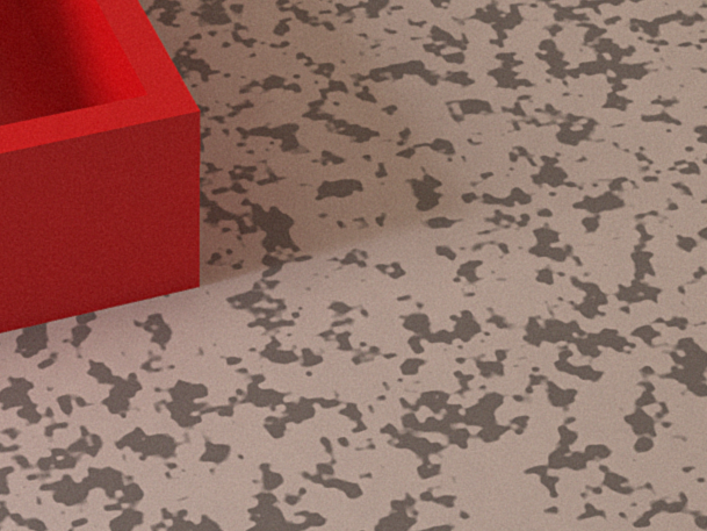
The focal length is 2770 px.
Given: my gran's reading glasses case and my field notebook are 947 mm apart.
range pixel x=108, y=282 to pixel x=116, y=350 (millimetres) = 23
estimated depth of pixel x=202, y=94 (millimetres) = 1001
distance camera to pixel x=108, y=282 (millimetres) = 907
